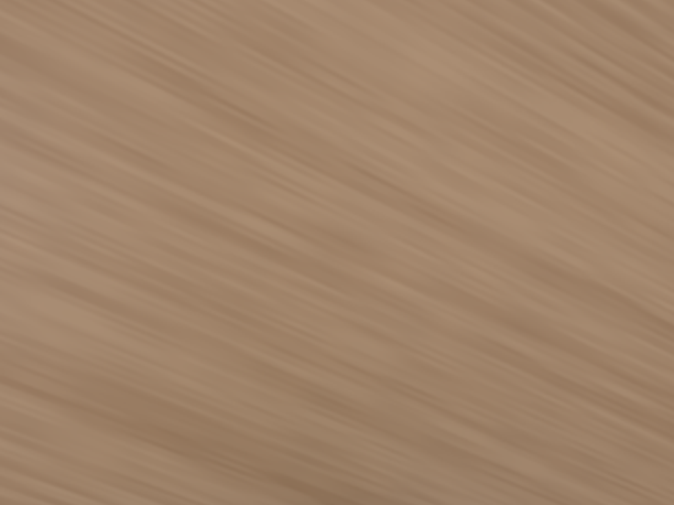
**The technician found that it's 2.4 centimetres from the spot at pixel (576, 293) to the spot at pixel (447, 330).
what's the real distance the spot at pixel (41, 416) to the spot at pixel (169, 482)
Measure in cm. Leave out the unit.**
2.5

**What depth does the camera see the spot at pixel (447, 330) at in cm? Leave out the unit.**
11.9

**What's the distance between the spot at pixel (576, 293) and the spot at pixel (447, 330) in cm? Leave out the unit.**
2.4

